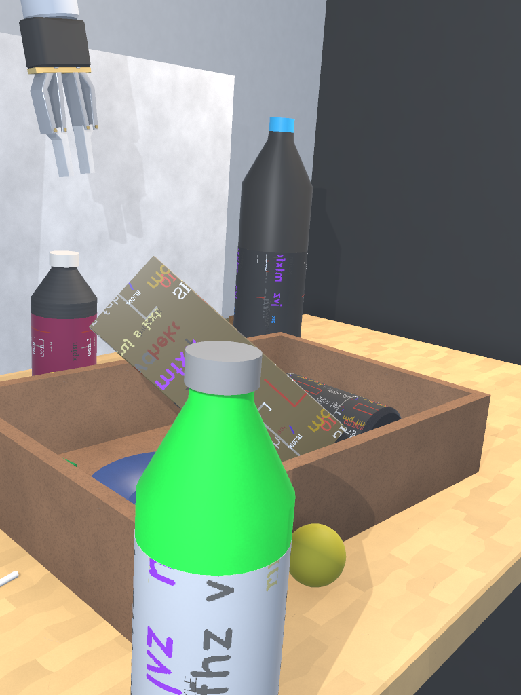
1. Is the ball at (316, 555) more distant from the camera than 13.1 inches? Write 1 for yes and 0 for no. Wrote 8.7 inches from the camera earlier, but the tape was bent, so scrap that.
1
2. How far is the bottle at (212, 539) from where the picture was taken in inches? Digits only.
10.4
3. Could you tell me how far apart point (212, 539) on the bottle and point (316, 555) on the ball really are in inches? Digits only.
7.9
